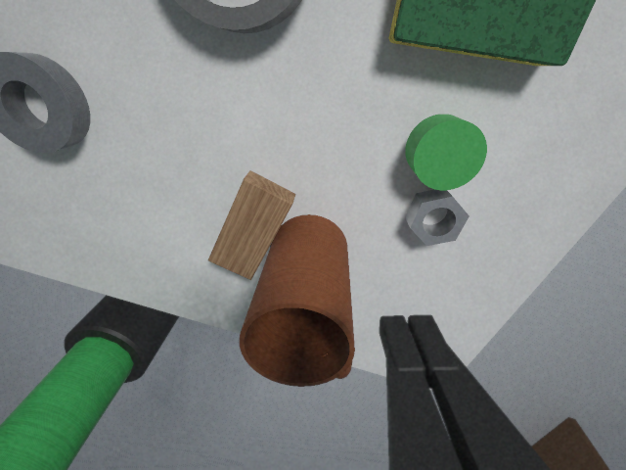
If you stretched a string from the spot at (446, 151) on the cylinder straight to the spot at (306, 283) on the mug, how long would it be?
Straight line: 12.8 cm.
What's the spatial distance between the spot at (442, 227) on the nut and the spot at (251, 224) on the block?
The distance is about 15.5 cm.
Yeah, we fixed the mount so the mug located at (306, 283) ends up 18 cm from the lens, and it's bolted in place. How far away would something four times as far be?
It works out to 72 cm.
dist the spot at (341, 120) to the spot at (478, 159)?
It comes to 9.6 cm.
